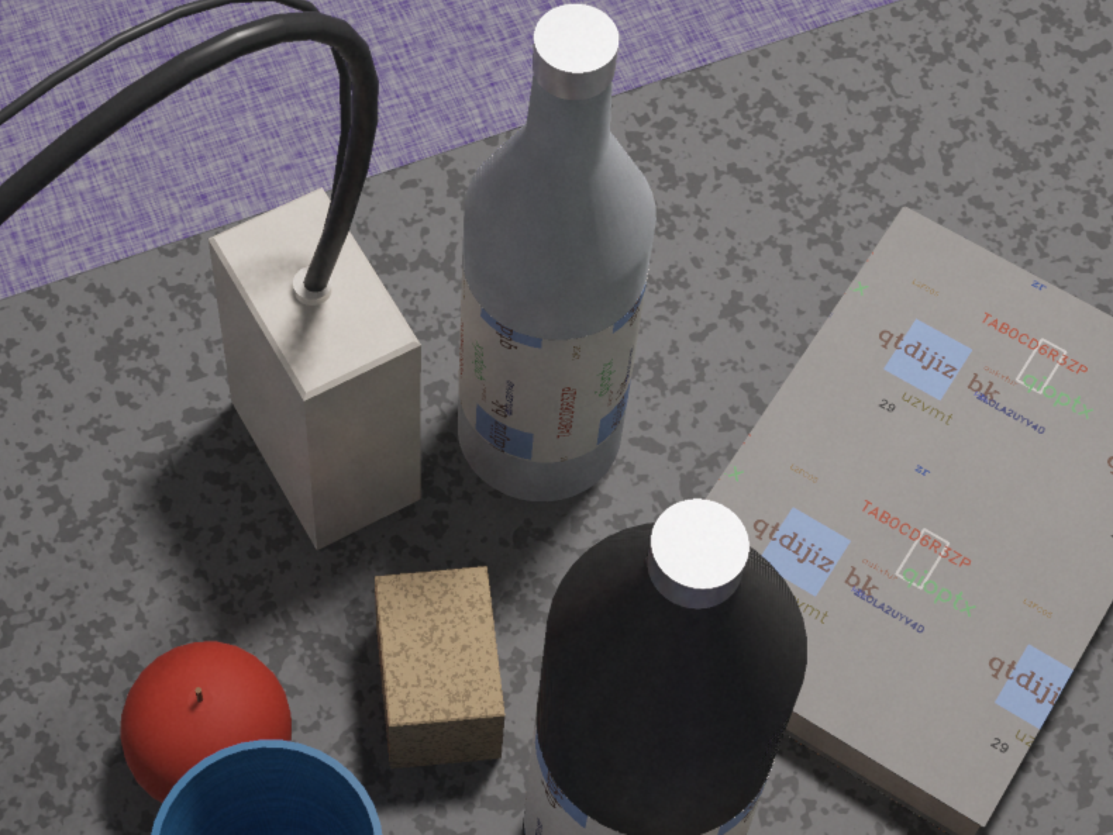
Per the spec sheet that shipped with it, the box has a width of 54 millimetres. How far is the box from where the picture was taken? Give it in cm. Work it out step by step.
Real size = 5.4 cm (from the question)
Opposite edges: (380, 672), (498, 661)
Apparent size = sqrt((498 - 380)**2 + (672 - 661)**2) = 119 px
Focal length ~ 2410 px
Distance from the camera = focal length * real size / apparent size = 2410 * 5.4 / 119 = 109.4 cm
